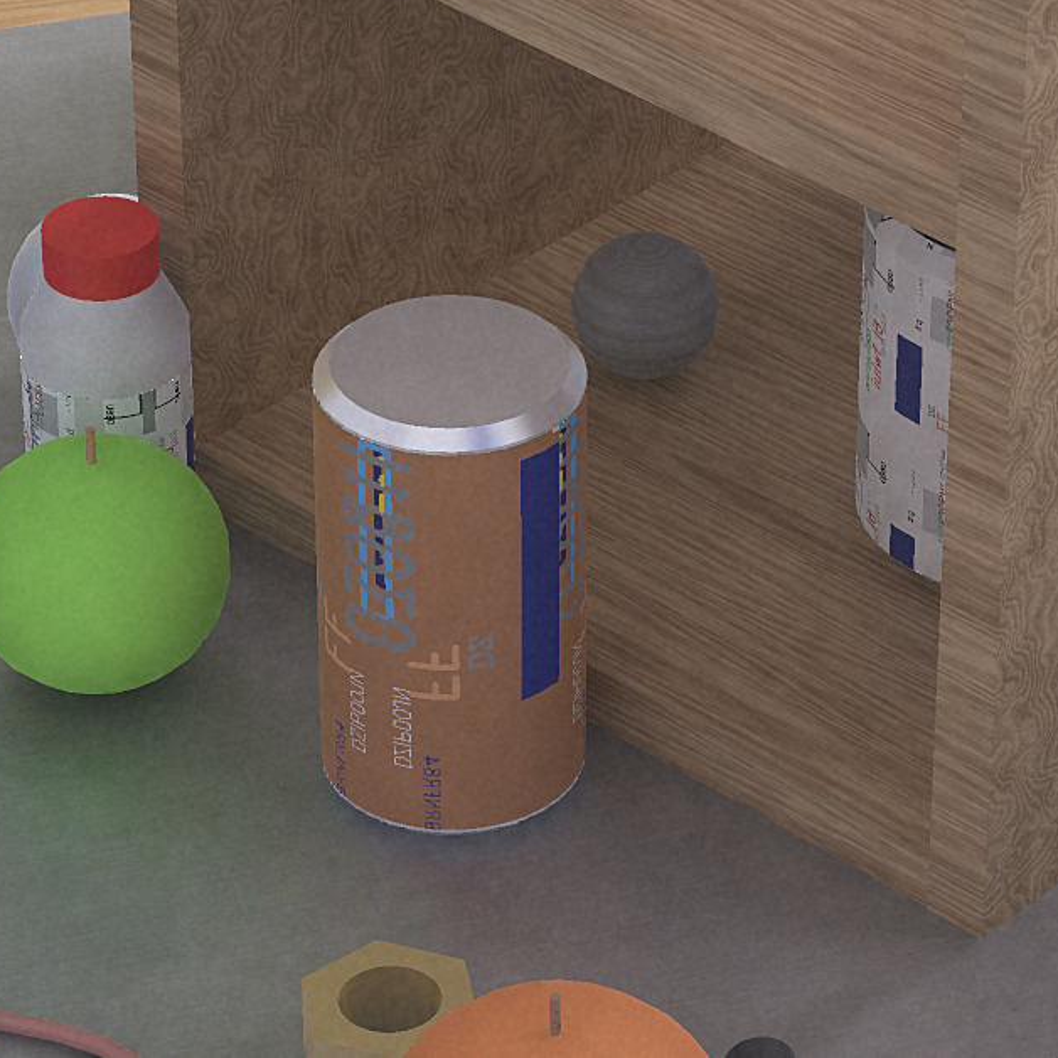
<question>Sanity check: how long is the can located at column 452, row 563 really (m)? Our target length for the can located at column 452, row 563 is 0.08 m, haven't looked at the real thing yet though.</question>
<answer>approximately 0.13 m</answer>
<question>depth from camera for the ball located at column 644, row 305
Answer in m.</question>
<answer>approximately 1.62 m</answer>
